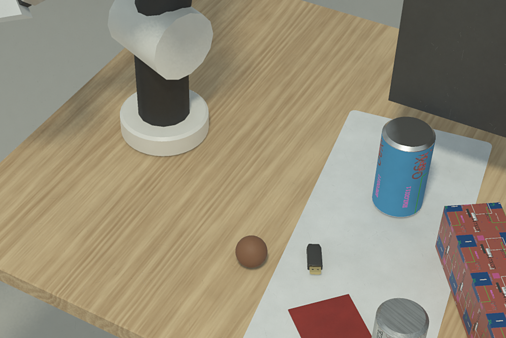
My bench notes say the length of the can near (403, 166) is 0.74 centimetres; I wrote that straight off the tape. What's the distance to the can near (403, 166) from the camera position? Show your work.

0.74 centimetres can't be right, so I'll go by the picture.
Physical span ≈ 13.3 cm
Opposite edges: (396, 217), (411, 116)
Span in pixels = √((411 - 396)² + (217 - 116)²) = 102 px
Focal length ≈ 950 px
Depth = focal length × physical span / span in pixels = 950 × 13.3 / 102 = 123.9 cm
